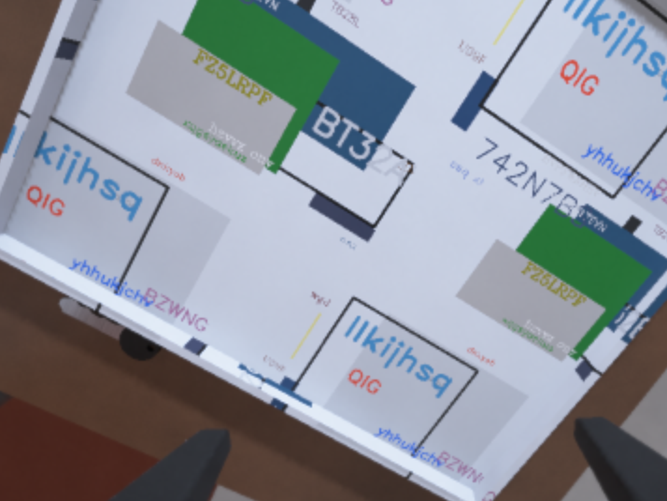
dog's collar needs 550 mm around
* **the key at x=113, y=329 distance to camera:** 239 mm.
